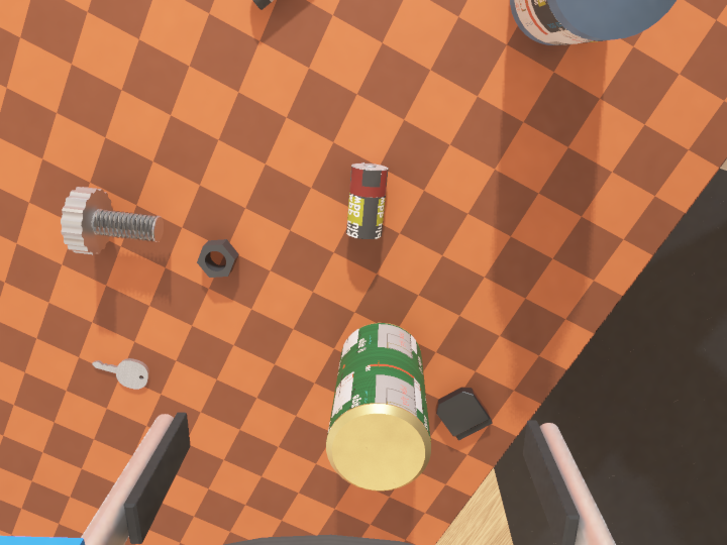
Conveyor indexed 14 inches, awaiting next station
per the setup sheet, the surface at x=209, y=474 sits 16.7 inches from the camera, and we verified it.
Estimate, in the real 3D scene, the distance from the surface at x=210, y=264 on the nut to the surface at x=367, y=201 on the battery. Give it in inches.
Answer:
4.4 inches
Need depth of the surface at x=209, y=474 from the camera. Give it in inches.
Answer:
That's given as 16.7 inches.
